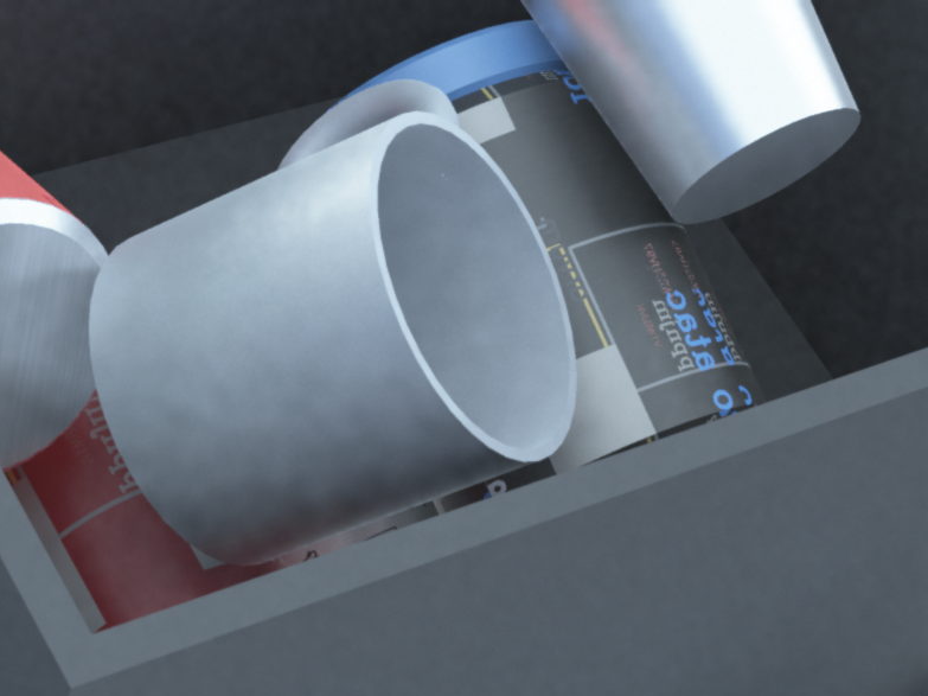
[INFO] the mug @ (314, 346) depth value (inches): 24.6
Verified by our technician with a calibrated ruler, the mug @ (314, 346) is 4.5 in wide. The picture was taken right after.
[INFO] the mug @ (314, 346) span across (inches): 4.5
